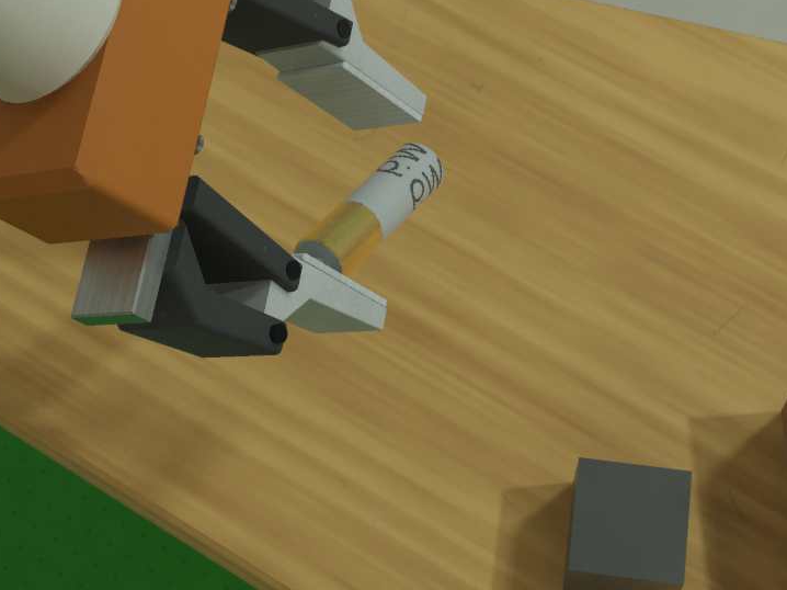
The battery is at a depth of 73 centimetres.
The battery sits 73 centimetres from the camera.
